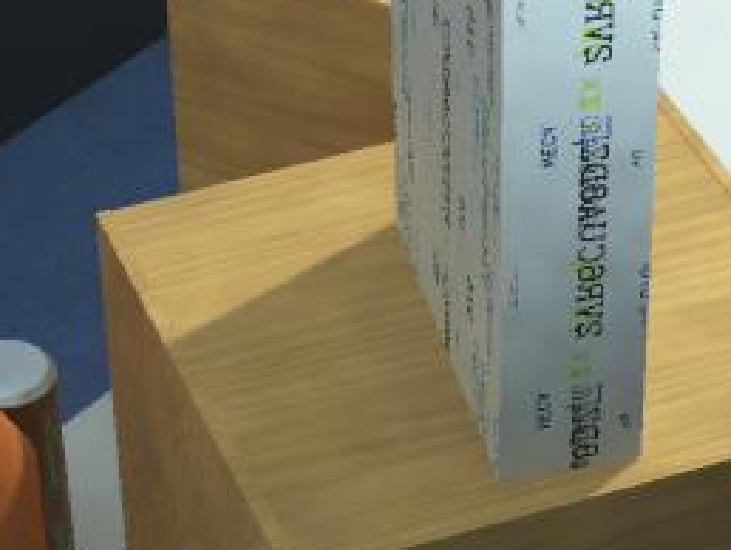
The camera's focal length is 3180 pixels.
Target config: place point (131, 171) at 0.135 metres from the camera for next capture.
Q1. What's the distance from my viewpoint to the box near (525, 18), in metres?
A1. 1.192 m

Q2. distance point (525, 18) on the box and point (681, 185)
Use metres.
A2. 0.317 m

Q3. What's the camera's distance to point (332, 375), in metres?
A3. 1.39 m

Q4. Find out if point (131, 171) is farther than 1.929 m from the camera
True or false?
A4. true

